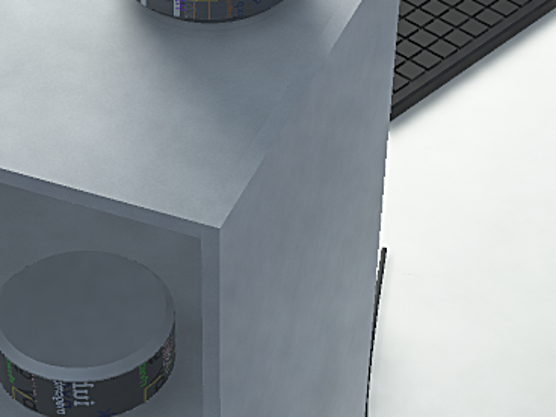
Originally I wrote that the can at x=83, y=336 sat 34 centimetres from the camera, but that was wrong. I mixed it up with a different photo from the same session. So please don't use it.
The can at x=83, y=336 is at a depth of 77.5 centimetres.
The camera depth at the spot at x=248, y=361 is 68.3 centimetres.
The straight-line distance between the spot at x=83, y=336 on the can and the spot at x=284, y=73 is 17.7 centimetres.
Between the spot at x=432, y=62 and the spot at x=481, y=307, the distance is 24.4 centimetres.
